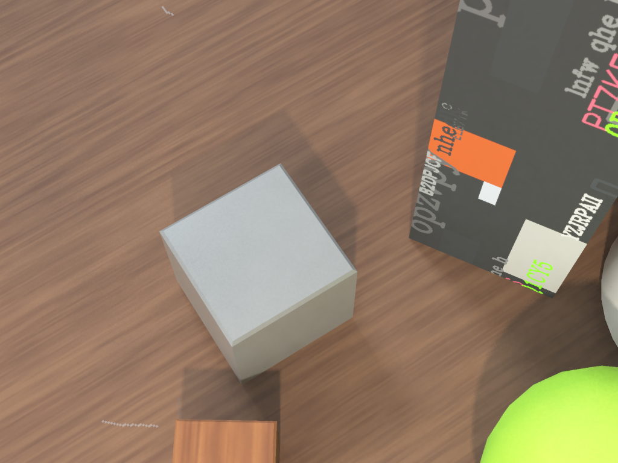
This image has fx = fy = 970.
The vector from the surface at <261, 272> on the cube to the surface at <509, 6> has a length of 4.8 inches.
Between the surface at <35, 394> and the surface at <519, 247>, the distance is 6.9 inches.
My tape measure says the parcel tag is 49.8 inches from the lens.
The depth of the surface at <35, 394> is 13.5 inches.
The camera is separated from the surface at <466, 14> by 9.4 inches.
